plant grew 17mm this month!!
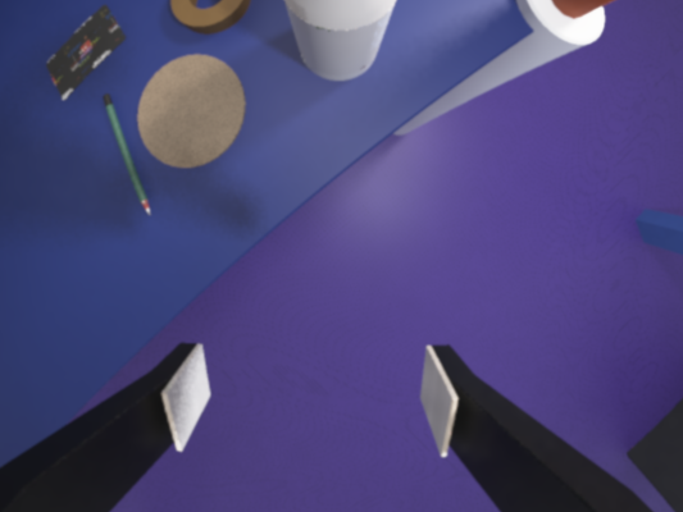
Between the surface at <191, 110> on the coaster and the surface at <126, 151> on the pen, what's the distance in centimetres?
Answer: 6.8 centimetres.
